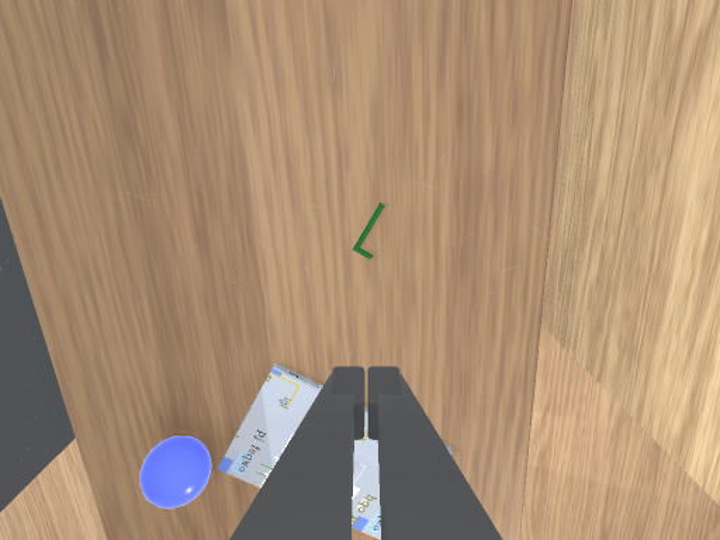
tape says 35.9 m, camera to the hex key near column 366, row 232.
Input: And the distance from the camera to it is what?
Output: About 35.9 centimeters, going by the photo. Is 35.9 m a typo?
